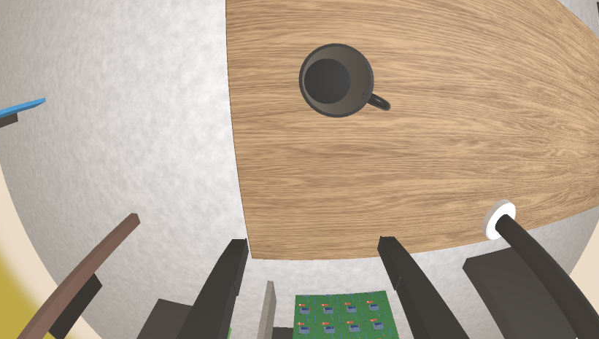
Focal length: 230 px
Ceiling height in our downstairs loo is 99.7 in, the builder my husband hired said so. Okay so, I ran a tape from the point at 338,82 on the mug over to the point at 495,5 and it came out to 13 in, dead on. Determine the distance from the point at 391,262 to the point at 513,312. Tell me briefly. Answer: Between the point at 391,262 and the point at 513,312, the distance is 68 in.
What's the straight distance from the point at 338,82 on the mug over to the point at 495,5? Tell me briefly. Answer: Straight-line distance, the point at 338,82 on the mug to the point at 495,5: 13 in.
